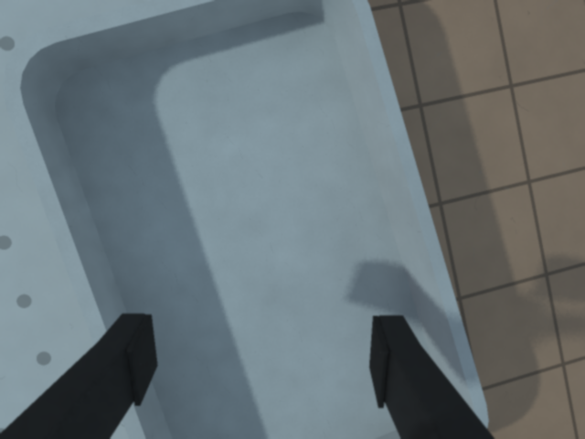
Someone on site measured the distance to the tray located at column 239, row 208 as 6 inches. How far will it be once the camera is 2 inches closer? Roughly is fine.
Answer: 4 inches
